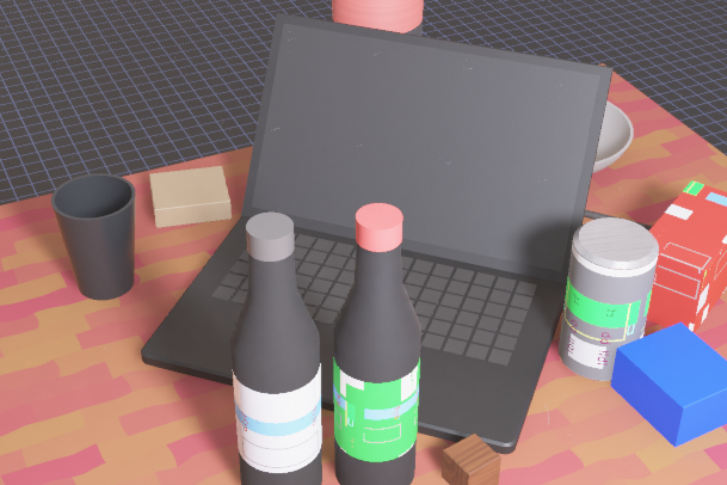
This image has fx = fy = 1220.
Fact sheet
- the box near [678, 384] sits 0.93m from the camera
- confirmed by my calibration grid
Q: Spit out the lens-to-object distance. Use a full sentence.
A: The depth of the box near [678, 384] is 0.93m.
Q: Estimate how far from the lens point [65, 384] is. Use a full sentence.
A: Relative to the camera, point [65, 384] sits at a depth of 0.988m.
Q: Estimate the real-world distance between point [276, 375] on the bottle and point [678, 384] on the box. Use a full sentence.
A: The vector from point [276, 375] on the bottle to point [678, 384] on the box has a length of 0.324m.
